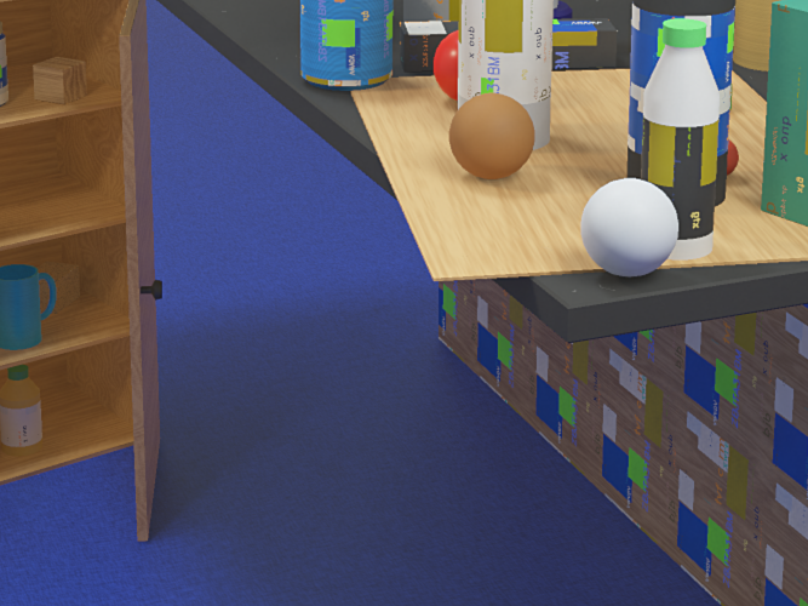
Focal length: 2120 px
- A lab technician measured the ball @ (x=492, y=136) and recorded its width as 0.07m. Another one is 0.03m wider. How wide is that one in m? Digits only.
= 0.1
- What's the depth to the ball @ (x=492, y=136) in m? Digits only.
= 1.73
